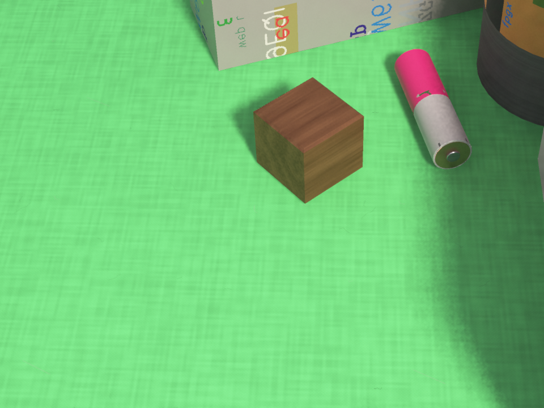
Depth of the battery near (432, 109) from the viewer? The camera is 51.3 cm from the battery near (432, 109).
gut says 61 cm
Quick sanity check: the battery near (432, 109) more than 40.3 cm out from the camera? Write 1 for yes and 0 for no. 1
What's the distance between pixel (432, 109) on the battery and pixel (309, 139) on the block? About 6.8 cm, straight-line.
